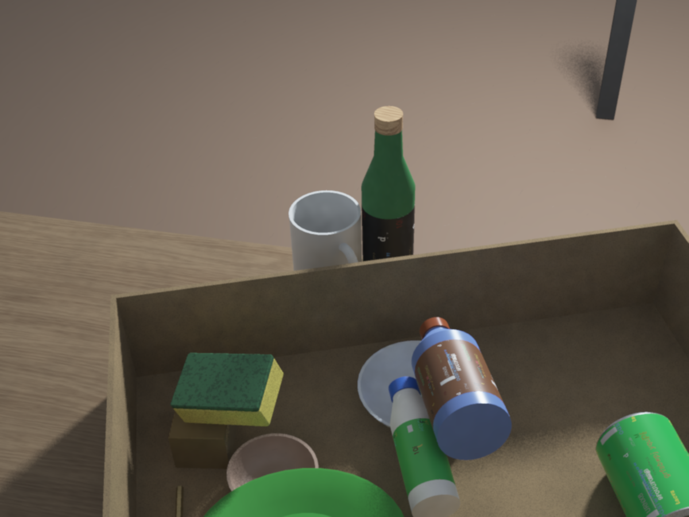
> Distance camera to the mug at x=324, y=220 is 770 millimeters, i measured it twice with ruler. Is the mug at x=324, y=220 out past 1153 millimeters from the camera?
nope
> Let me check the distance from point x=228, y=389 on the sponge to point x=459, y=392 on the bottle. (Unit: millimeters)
153 millimeters
